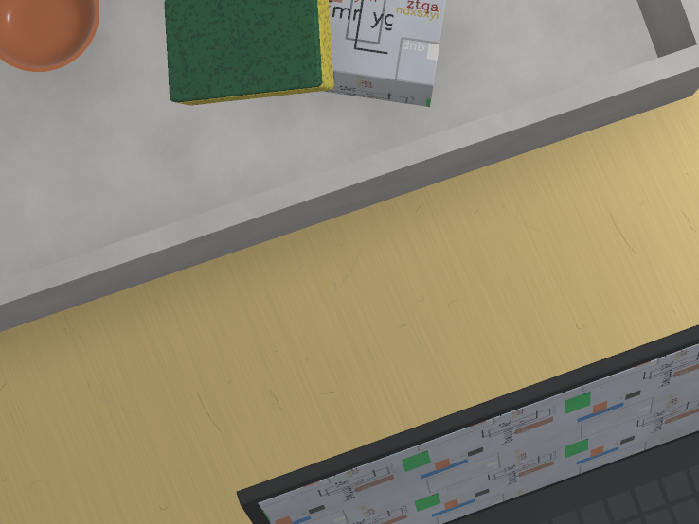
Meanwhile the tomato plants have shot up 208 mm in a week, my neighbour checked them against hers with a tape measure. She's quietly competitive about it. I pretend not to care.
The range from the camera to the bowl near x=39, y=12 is 1264 mm.
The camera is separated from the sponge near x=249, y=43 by 1160 mm.
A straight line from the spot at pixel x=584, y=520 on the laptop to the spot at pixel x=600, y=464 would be 39 mm long.
